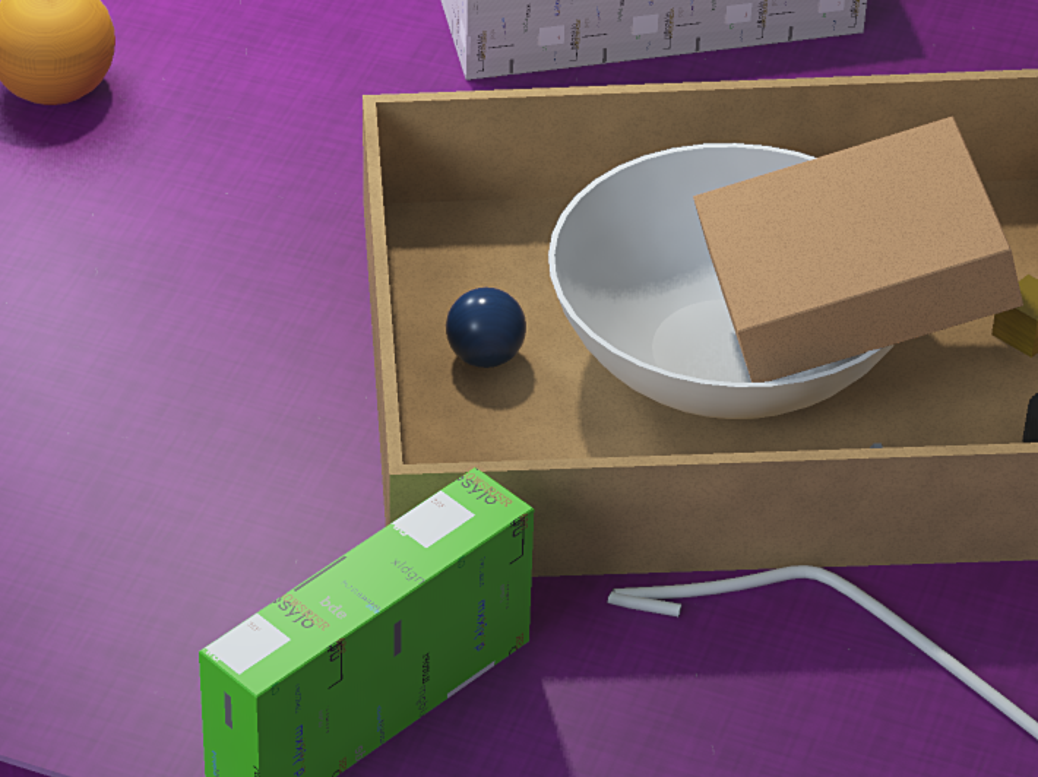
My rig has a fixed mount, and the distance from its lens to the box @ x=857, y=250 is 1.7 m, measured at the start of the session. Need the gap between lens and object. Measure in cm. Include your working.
Distance = 170.0 cm, as given
So the depth is 170.0 cm.
